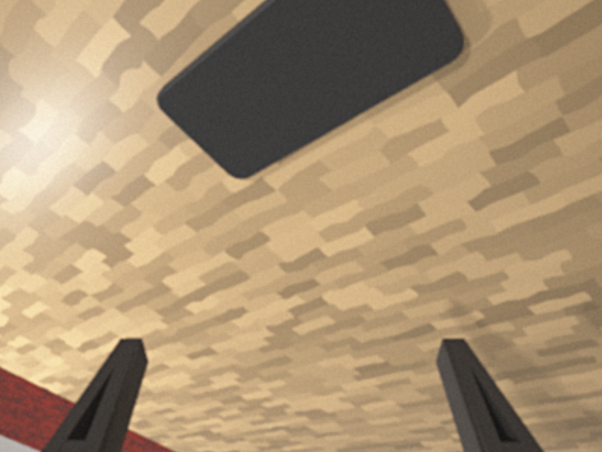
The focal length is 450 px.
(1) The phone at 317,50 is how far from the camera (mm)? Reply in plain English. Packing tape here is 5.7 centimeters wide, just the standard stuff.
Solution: The distance between the lens and the phone at 317,50 is 213 millimetres.
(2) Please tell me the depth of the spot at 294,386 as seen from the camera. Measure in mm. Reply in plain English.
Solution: The range from the camera to the spot at 294,386 is 496 millimetres.
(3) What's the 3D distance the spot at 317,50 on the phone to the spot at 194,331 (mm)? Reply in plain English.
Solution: The distance from the spot at 317,50 on the phone to the spot at 194,331 is 316 millimetres.
